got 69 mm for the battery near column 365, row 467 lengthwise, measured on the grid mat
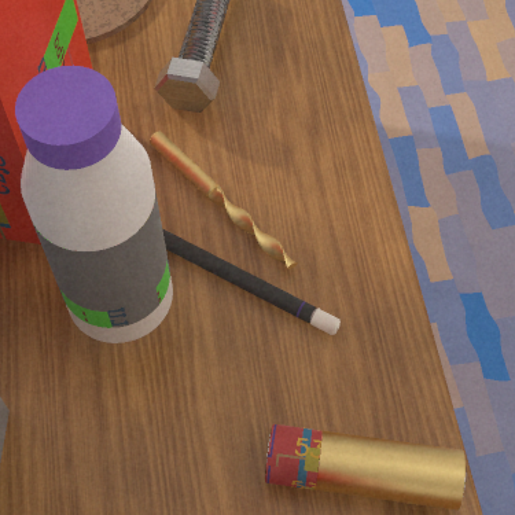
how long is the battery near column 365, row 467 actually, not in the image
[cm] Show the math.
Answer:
Actual size ≈ 6.9 cm (given)
No estimate is needed, so the answer is 6.9 cm.
